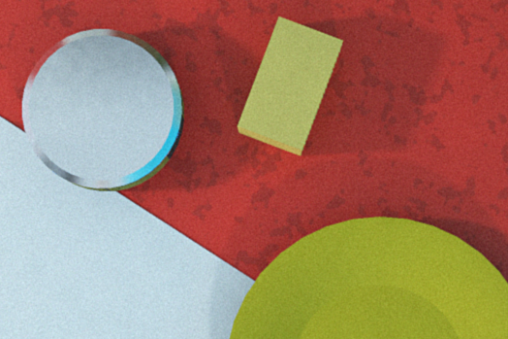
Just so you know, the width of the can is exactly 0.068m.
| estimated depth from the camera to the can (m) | 0.691 |
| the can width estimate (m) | 0.068 |
